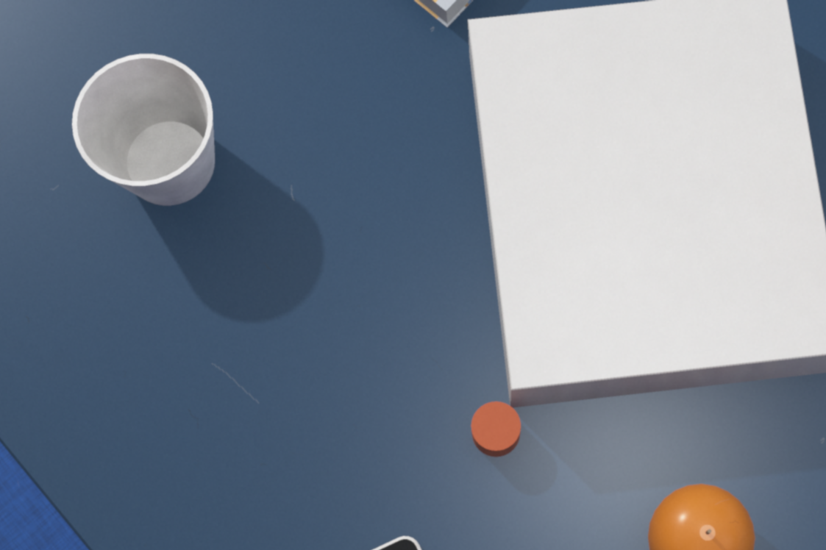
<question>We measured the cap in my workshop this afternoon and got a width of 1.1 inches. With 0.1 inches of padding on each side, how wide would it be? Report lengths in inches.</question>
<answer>1.3 inches</answer>
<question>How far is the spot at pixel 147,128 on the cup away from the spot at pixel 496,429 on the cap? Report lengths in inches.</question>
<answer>about 11.4 inches</answer>
